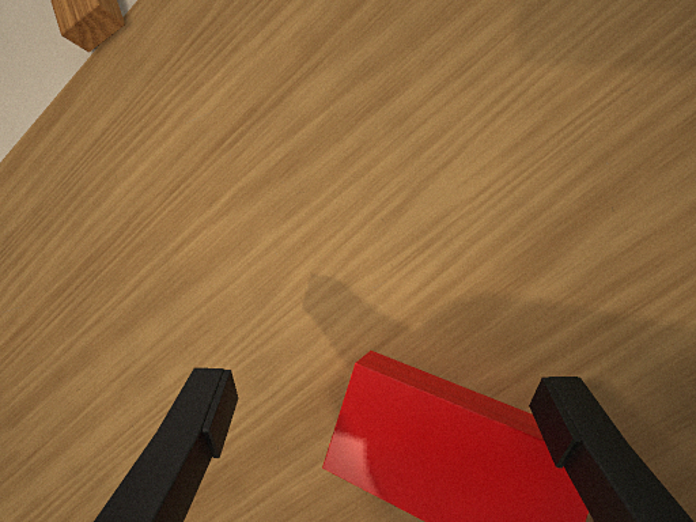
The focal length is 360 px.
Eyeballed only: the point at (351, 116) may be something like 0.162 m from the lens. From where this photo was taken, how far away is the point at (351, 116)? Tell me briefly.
Depth: 0.165 m.
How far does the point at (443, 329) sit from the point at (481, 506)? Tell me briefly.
Close to 0.06 m.
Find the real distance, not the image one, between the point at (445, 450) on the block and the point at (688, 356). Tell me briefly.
The distance is about 0.09 m.
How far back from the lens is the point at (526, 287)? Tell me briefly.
I'd estimate 0.141 m.
